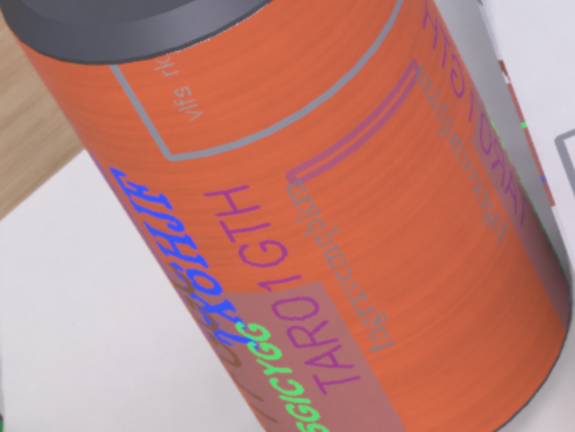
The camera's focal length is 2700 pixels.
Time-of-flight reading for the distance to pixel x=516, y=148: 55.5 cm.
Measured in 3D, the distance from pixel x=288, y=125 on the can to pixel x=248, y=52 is 1.7 cm.
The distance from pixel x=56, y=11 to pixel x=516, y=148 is 14.6 cm.
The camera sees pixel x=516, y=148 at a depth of 55.5 cm.
